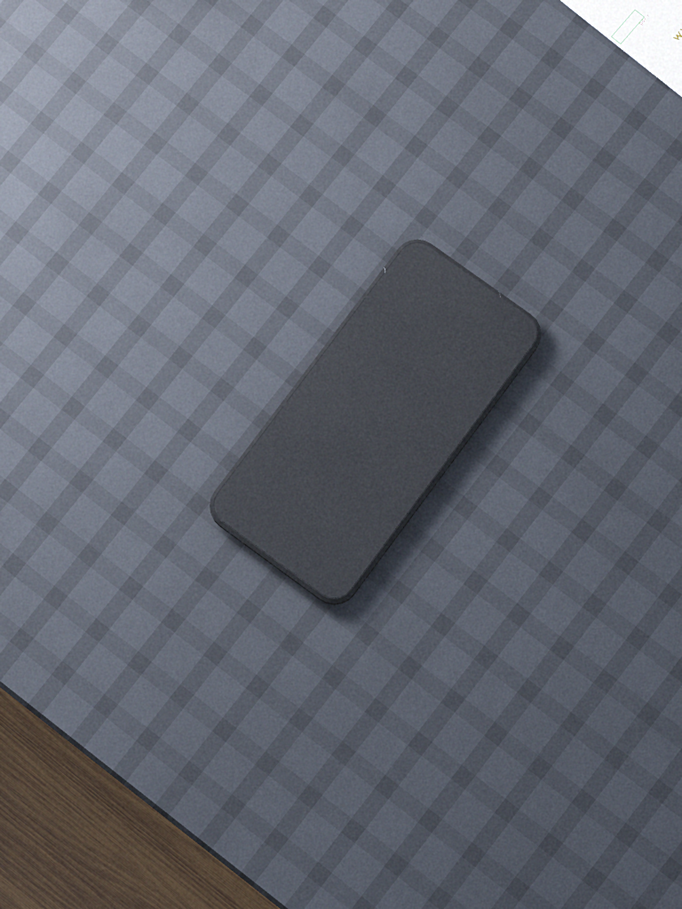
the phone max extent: 14.5 centimetres
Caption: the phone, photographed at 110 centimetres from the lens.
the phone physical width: 7.4 centimetres
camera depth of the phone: 110 centimetres
